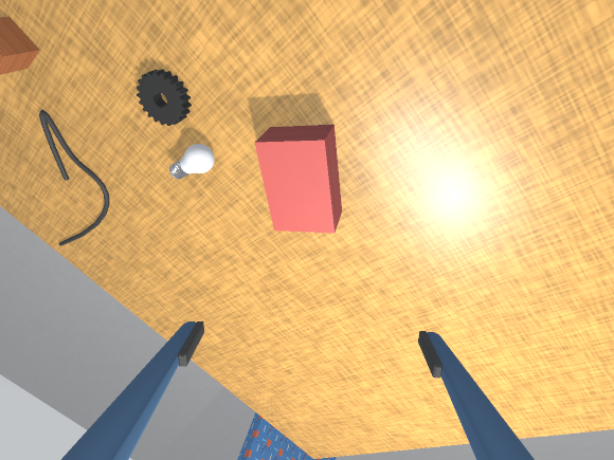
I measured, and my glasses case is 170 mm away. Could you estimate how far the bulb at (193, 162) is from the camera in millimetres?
330
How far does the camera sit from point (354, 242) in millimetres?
369
